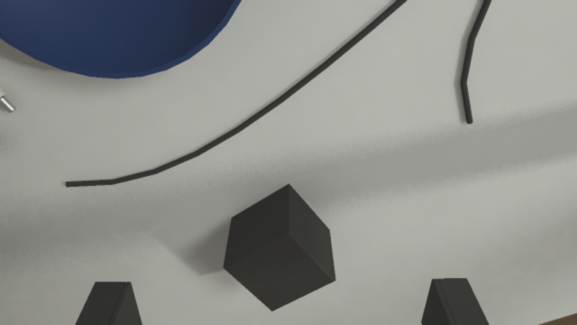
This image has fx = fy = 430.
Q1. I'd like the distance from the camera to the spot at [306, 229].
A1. Around 11.9 inches.

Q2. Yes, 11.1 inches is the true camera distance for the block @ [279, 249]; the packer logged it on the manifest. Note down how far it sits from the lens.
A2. 11.1 inches.

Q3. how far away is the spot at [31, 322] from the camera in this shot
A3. Around 16 inches.

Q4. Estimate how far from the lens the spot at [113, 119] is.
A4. Around 11.5 inches.

